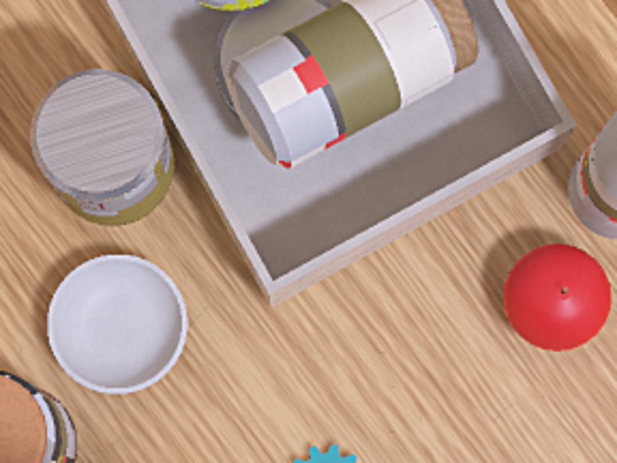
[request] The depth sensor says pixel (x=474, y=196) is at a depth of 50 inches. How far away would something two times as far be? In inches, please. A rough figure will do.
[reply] That comes to 100 inches.
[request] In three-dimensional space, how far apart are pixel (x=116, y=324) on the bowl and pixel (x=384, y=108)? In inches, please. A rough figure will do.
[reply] 8 inches
